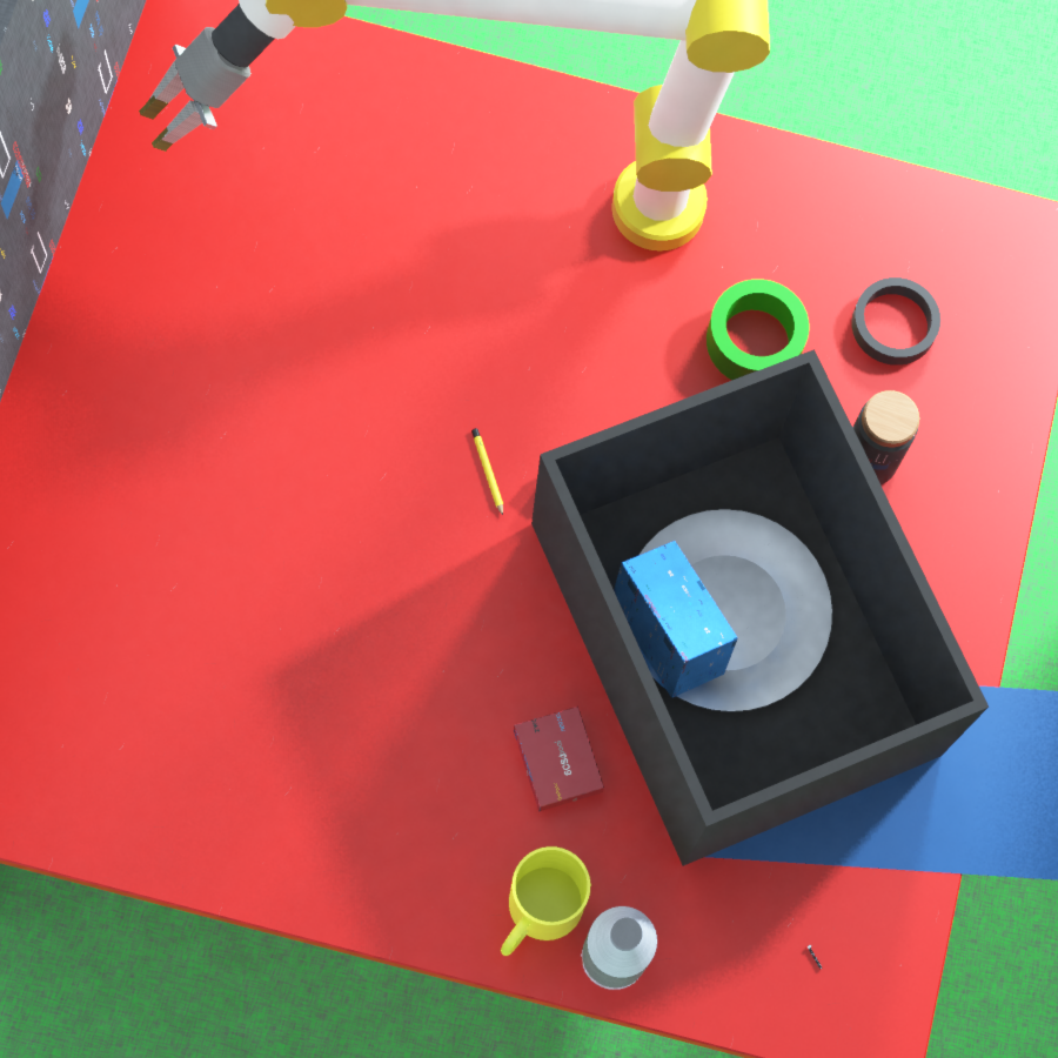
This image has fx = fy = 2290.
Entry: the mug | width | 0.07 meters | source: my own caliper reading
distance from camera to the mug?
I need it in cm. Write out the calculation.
Real size ≈ 7.0 cm (given)
Edges: (509, 898), (583, 909)
Apparent size = √((583 - 509)² + (909 - 898)²) = 75 px
Distance = focal length × real size / apparent size = 2290 × 7.0 / 75 = 213.7 cm
